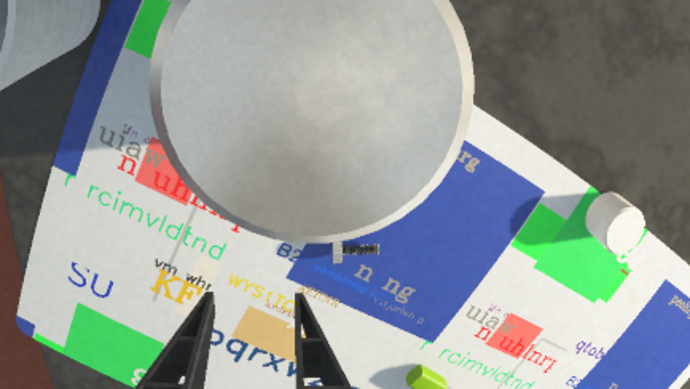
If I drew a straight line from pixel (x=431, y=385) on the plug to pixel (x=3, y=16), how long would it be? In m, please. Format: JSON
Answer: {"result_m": 0.291}
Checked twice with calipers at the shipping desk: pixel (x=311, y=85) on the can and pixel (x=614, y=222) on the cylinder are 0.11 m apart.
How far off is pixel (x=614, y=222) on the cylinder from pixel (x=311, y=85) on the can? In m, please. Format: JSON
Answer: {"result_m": 0.11}
